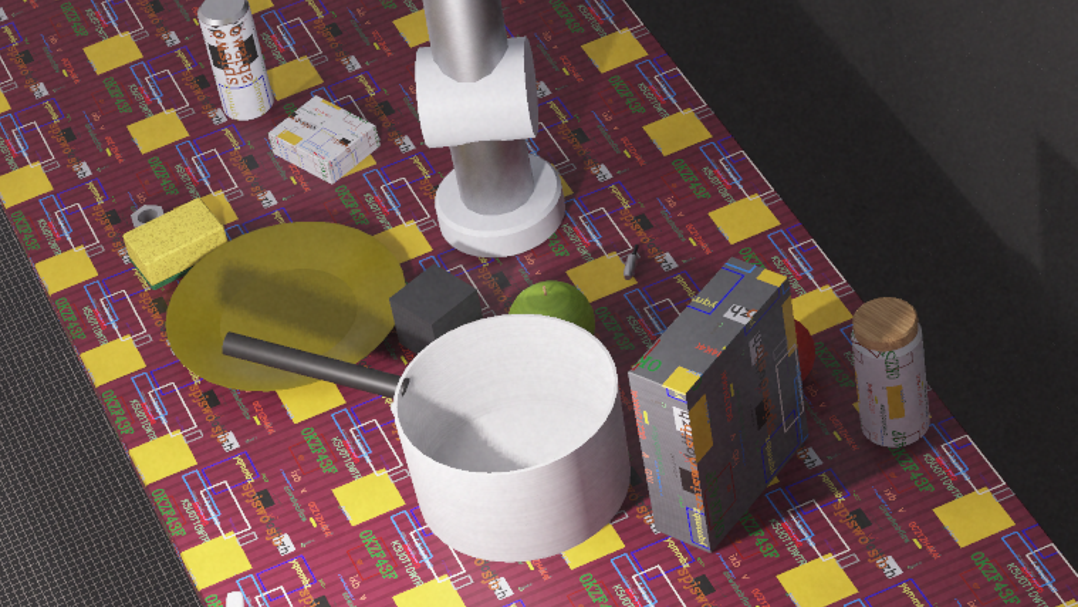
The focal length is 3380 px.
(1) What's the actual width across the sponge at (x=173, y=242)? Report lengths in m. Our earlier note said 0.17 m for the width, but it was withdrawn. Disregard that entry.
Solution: About 0.06 m.
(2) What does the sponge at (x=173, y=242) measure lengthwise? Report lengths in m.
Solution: About 0.09 m.
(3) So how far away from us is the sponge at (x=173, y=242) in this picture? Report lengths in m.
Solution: About 3.32 m.
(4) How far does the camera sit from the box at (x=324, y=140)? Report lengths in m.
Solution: About 3.4 m.
